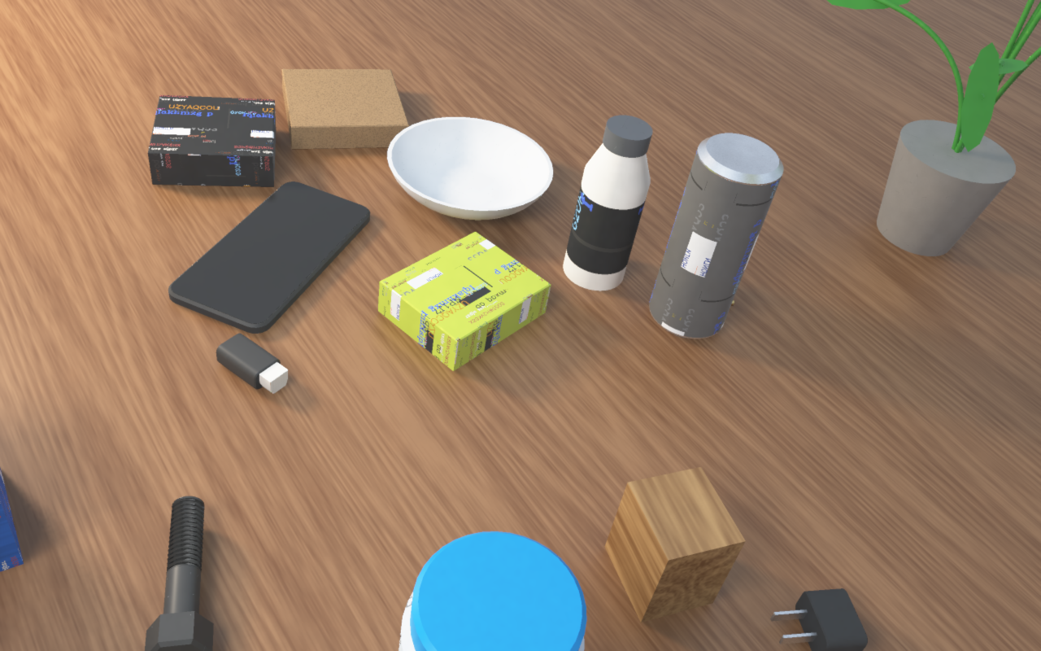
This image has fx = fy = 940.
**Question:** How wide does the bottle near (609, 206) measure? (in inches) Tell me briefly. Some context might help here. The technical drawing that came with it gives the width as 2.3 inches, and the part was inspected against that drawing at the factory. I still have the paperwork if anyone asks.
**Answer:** Based on your figure, 2.3 inches.

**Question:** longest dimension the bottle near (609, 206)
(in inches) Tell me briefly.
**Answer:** 6.6 inches end to end.

